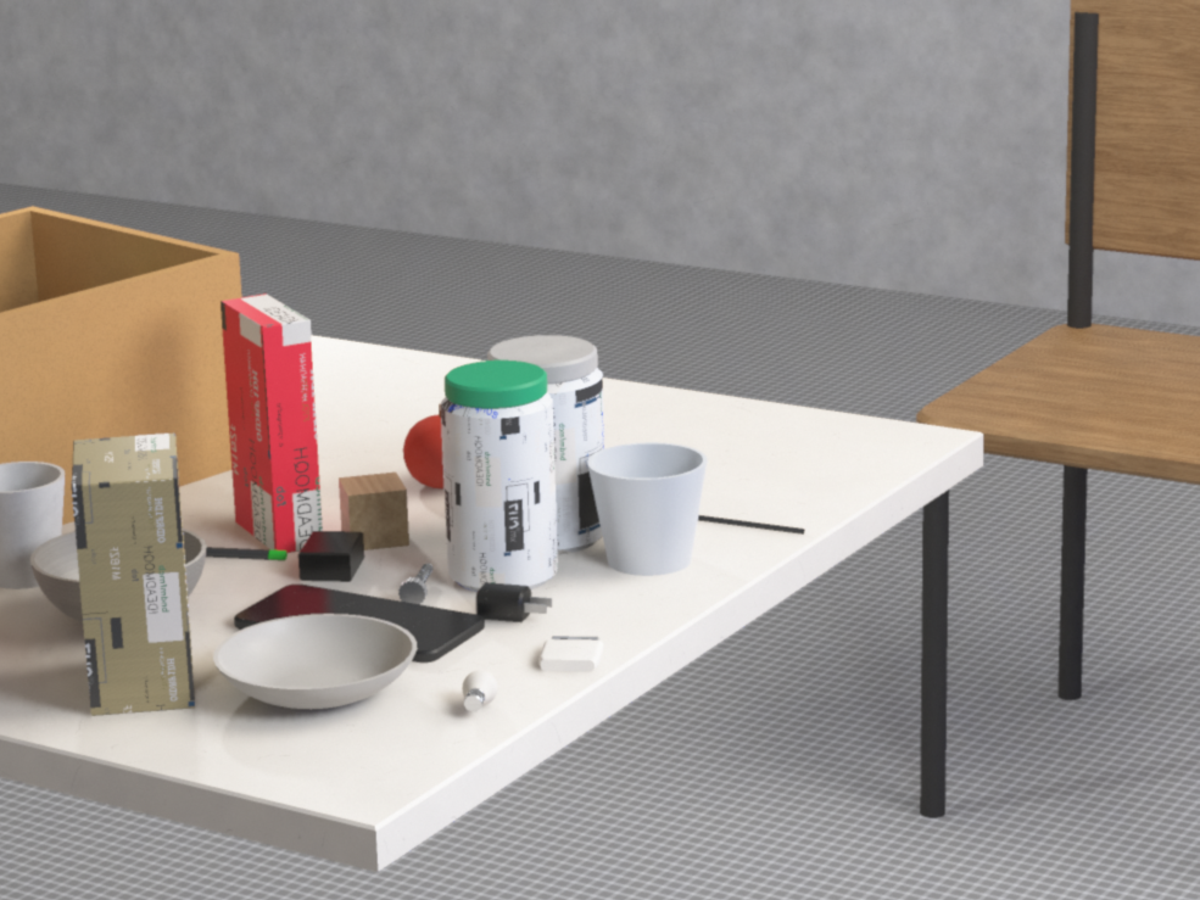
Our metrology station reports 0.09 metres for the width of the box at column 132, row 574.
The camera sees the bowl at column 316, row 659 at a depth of 2.81 metres.
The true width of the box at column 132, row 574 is 0.09 metres.
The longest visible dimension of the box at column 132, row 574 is 0.24 metres.
